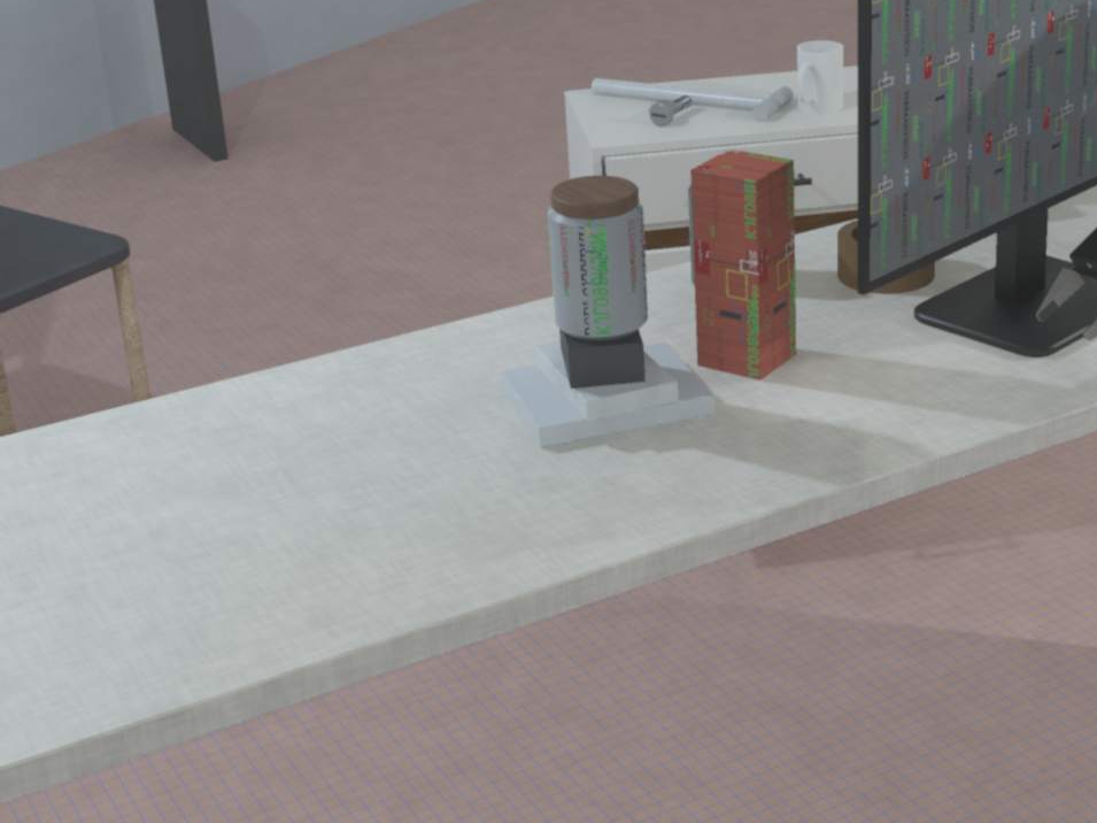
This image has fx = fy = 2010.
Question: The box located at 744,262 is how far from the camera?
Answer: 1.9 m

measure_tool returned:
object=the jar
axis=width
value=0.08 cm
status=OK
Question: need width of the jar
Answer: It looks closer to 0.08 m, so I'd double-check that 0.08 cm.

